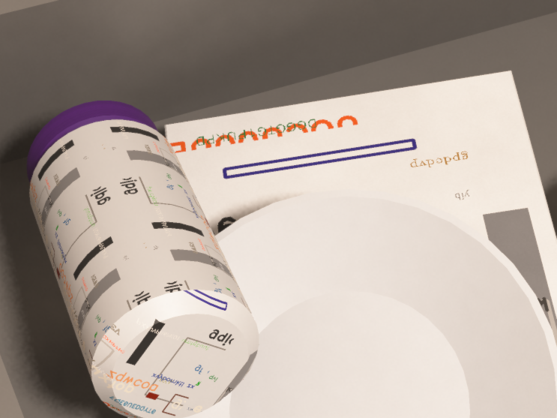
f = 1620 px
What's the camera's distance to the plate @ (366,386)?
Approximately 64.6 centimetres
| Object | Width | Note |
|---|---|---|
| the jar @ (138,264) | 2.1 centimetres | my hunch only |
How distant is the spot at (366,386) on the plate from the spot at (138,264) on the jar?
Approximately 12.2 centimetres
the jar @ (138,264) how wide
Approximately 6.1 centimetres
